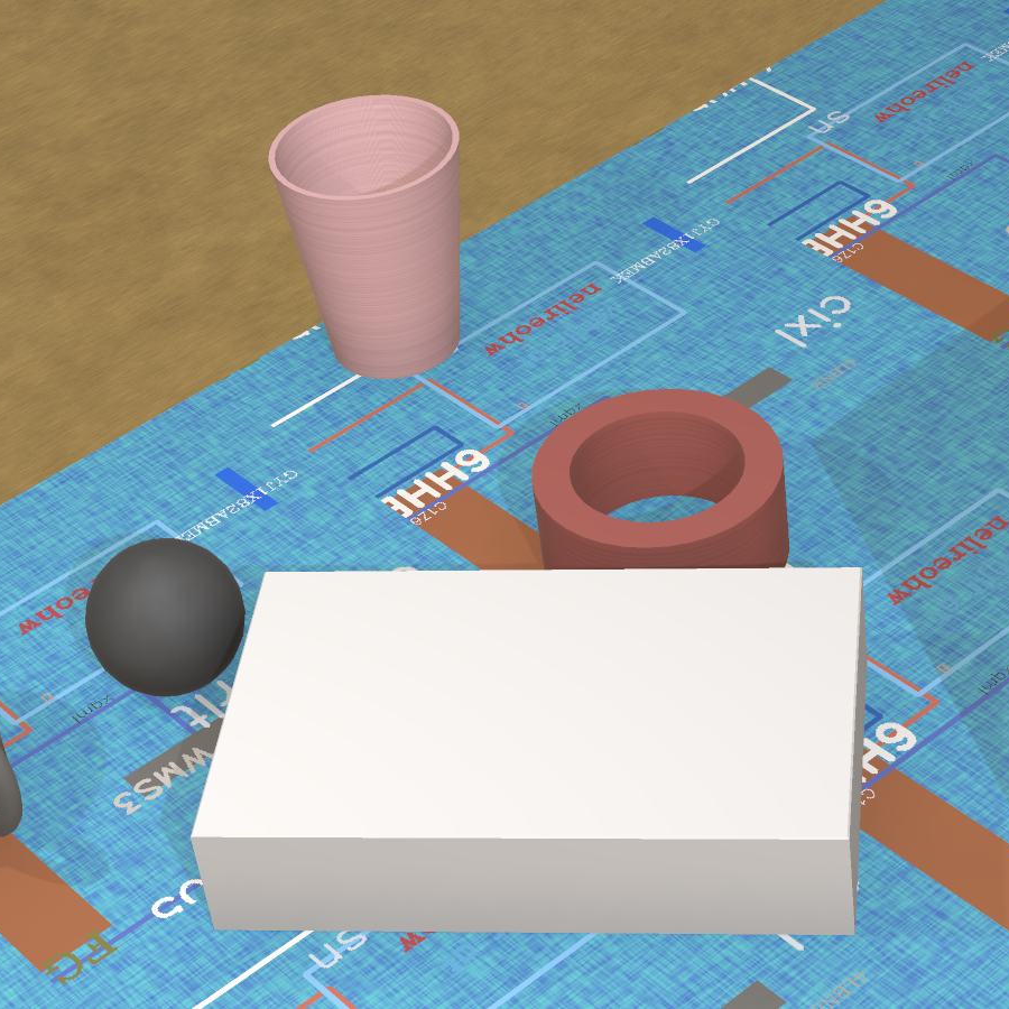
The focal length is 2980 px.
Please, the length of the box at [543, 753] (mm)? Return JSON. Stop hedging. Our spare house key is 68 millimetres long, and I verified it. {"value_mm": 251}
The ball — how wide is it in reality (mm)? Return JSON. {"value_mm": 66}
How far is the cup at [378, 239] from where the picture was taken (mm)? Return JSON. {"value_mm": 1366}
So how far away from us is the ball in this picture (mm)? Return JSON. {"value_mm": 1224}
